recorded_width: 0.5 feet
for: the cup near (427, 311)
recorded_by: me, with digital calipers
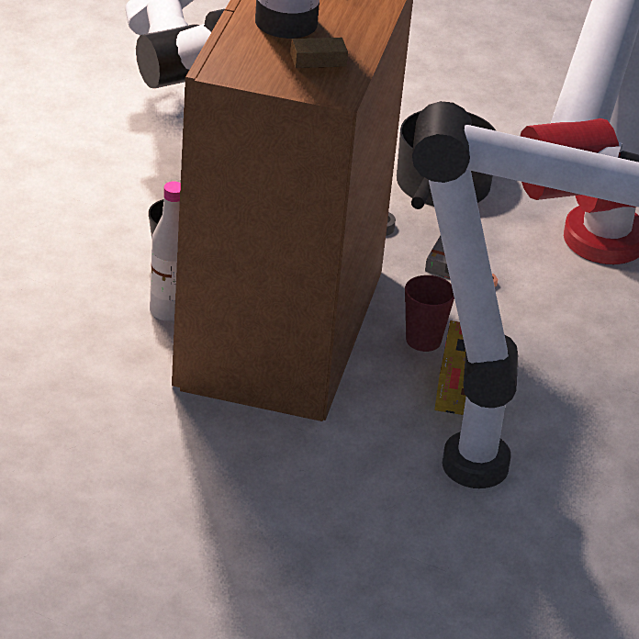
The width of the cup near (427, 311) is 0.5 feet.
